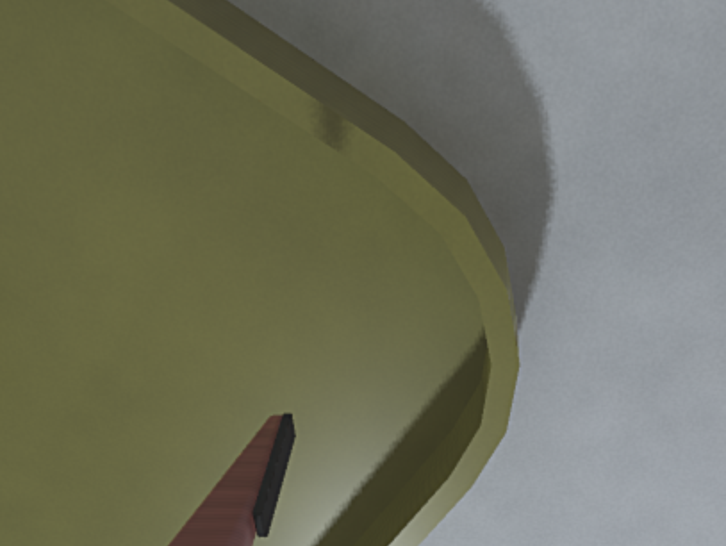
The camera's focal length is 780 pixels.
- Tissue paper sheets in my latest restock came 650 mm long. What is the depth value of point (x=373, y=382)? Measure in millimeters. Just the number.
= 171
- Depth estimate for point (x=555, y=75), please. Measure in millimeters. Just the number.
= 142
